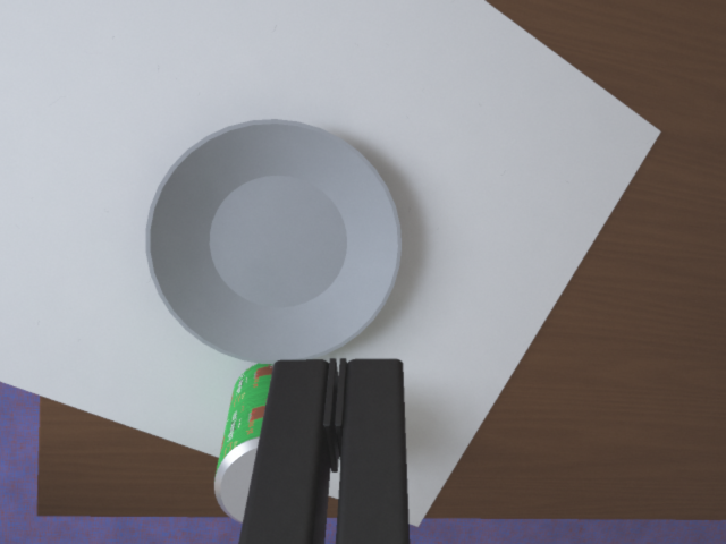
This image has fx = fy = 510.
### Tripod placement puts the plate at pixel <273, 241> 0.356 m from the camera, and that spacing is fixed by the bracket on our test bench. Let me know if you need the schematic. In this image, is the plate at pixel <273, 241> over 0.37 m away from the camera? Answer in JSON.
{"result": false}

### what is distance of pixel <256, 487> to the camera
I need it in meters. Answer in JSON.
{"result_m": 0.073}

